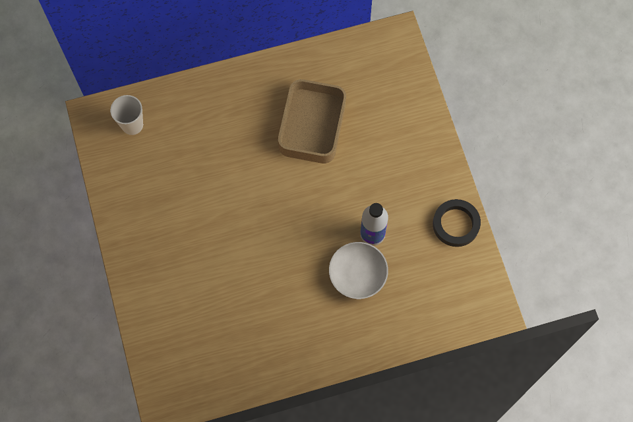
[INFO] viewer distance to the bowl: 2.61 m
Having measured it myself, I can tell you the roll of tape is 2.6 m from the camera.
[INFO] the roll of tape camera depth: 2.6 m
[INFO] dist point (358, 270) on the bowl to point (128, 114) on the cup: 0.67 m
